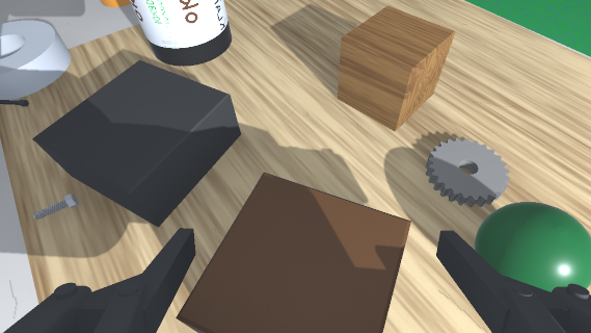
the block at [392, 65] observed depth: 17cm
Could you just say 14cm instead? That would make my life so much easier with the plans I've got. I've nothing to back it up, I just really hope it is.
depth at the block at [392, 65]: 17cm
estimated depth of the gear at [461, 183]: 16cm
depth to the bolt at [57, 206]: 17cm
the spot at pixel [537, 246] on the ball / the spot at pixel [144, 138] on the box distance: 17cm
